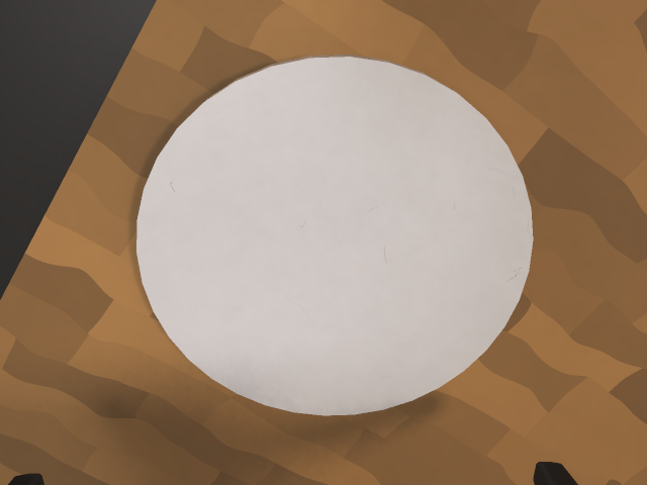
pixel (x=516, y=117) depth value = 121 mm
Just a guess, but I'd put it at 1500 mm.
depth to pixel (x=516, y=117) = 121 mm
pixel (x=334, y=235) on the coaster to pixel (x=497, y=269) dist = 39 mm
